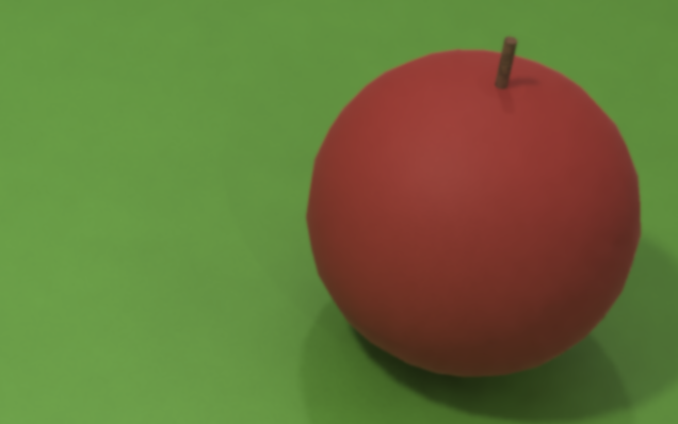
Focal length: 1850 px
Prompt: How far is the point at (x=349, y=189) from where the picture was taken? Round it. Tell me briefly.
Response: I'd say 35cm.

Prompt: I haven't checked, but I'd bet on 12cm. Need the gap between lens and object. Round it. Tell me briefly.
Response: The point at (x=349, y=189) sits about 35cm away.

